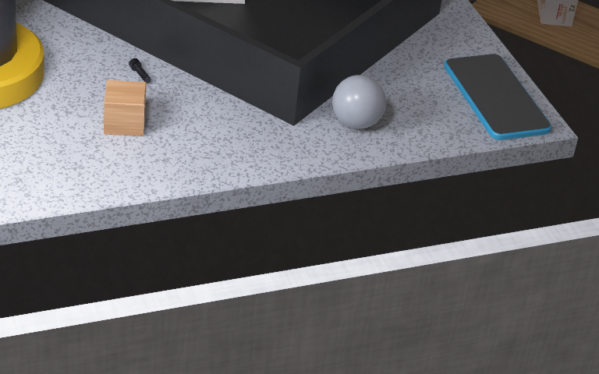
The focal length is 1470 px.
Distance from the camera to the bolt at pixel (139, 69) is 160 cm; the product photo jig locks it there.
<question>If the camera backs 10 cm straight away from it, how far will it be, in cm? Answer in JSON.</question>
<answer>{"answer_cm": 170}</answer>
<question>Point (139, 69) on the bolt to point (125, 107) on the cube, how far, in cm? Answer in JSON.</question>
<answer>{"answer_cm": 11}</answer>
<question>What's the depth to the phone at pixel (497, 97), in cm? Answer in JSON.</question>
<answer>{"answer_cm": 162}</answer>
